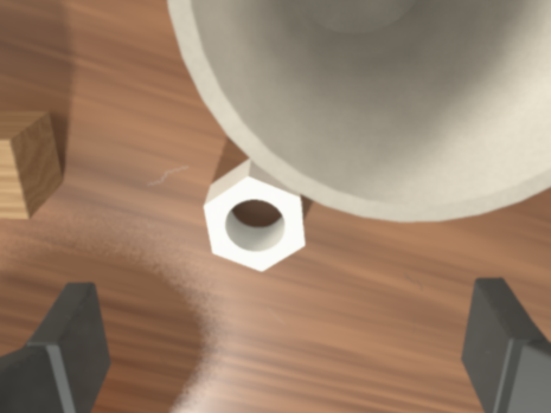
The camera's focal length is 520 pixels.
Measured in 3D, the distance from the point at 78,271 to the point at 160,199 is 48 mm.
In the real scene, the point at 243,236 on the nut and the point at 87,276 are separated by 69 mm, point to point.
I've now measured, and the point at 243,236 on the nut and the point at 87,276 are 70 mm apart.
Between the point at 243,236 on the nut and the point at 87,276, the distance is 70 mm.
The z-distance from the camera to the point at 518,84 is 98 mm.
